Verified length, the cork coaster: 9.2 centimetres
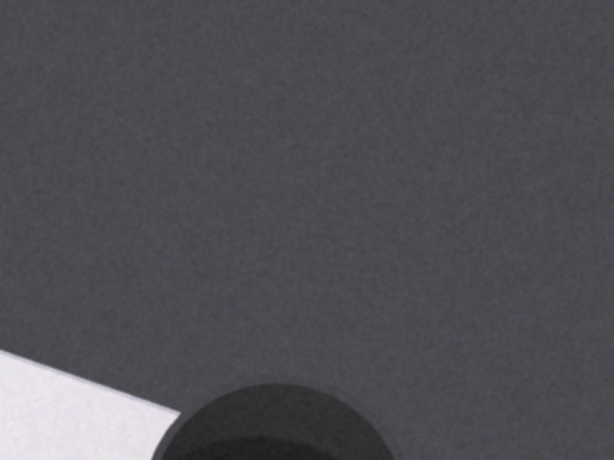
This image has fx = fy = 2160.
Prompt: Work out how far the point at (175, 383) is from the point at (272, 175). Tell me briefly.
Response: Close to 17 centimetres.

